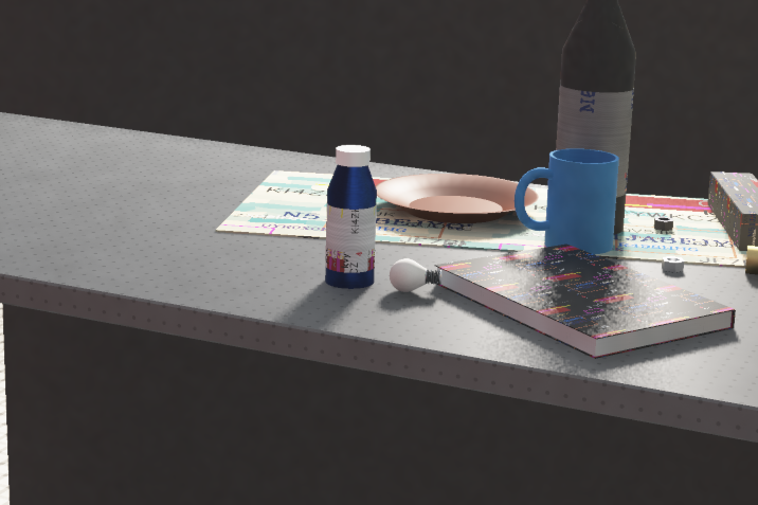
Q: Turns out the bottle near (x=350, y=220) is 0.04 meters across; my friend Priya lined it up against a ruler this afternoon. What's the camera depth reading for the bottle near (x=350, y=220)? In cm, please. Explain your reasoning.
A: True size ≈ 4.0 cm, as given
Opposite edges: (326, 216), (375, 217)
Size in pixels = sqrt((375 - 326)^2 + (217 - 216)^2) = 49 px
Focal length ≈ 1500 px
Depth = focal length * true size / size in pixels = 1500 * 4.0 / 49 = 122.4 cm
